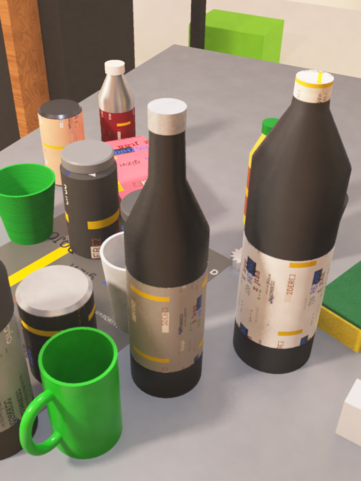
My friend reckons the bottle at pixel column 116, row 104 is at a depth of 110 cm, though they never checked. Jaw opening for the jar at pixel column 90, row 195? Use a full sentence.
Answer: In reality, the jar at pixel column 90, row 195 is 6.9 cm wide.
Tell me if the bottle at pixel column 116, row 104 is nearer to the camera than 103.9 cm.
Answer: Yep
